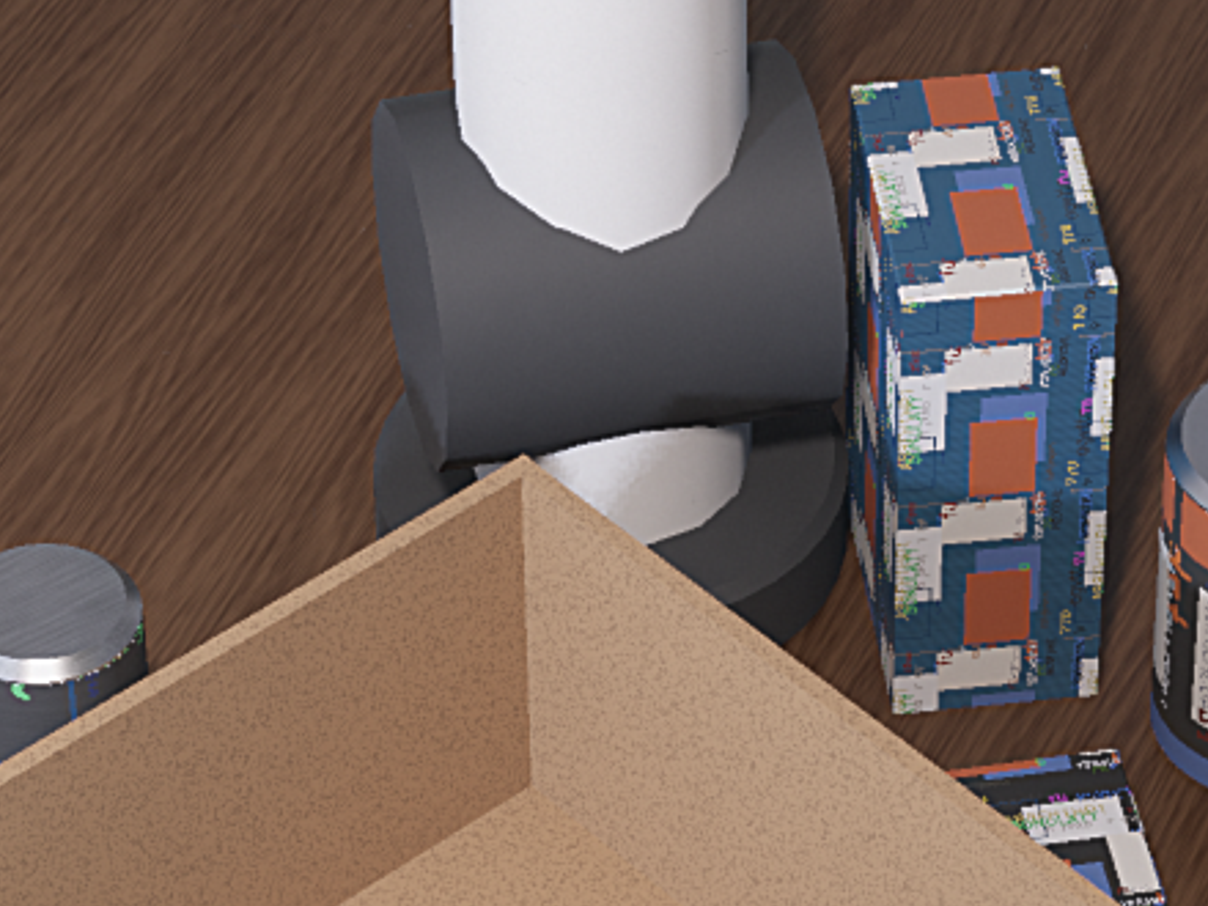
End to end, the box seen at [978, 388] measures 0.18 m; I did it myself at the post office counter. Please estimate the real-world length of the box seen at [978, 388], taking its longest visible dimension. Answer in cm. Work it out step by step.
Actual size = 18.0 cm (from the question)
No estimate is needed, so the answer is 18.0 cm.
